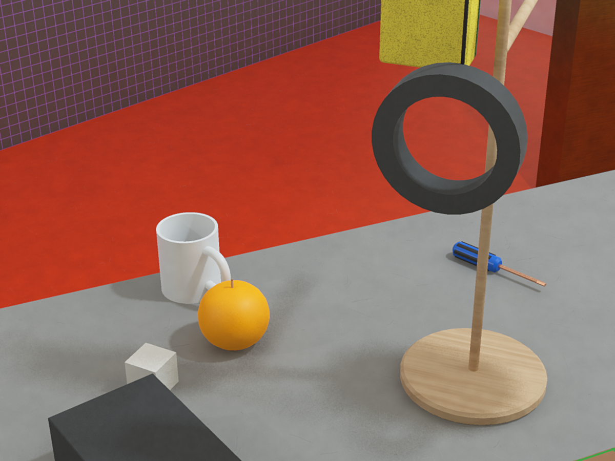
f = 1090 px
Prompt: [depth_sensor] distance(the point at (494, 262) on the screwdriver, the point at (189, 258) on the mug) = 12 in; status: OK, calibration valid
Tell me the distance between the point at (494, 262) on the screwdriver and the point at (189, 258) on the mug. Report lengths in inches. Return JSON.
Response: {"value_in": 12}

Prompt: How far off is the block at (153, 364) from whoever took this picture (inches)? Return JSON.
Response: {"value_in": 36.2}

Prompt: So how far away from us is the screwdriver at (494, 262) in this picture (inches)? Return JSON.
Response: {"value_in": 42.9}

